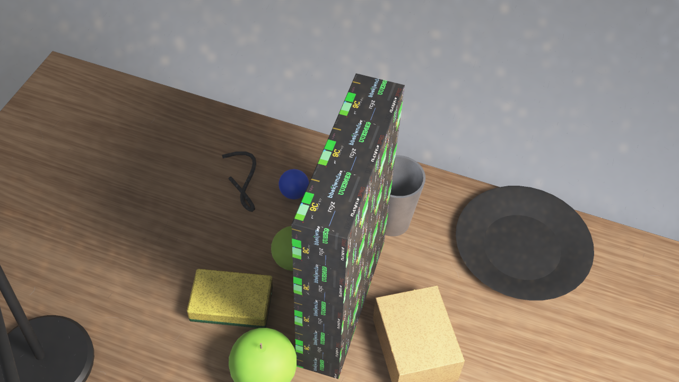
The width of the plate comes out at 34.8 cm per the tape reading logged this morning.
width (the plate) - 34.8 cm
